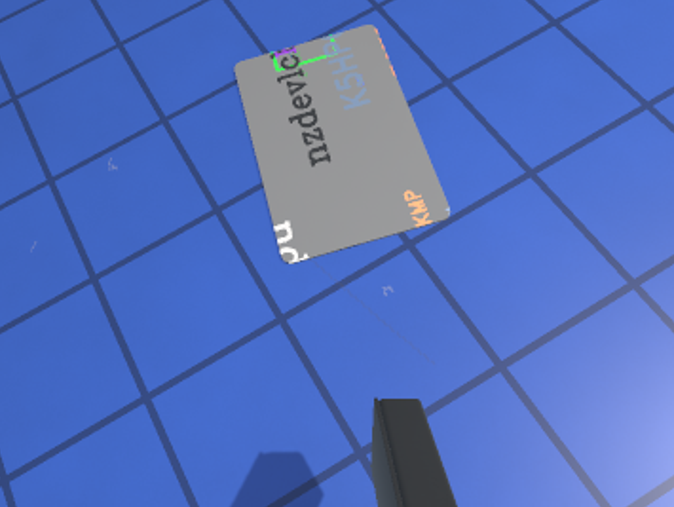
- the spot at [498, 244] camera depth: 19.6 cm
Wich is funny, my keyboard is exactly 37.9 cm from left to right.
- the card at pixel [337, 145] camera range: 21.7 cm
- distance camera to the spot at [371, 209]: 20.5 cm
